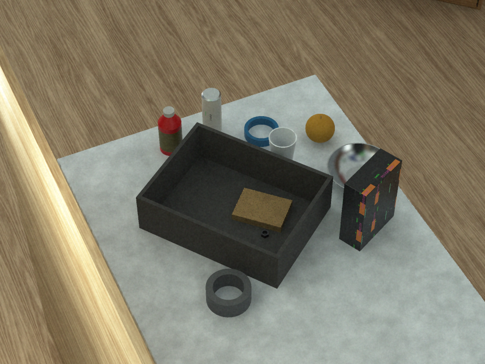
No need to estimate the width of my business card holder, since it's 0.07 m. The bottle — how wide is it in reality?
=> 0.06 m.
